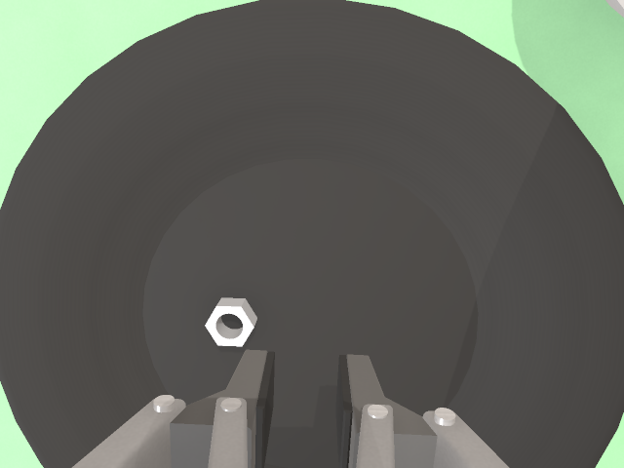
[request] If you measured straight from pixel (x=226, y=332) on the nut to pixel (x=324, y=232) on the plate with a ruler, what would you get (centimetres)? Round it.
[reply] 5
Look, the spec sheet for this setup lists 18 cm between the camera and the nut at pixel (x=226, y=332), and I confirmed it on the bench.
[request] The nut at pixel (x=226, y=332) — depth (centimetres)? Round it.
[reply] 18
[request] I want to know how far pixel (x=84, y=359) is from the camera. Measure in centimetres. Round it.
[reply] 18
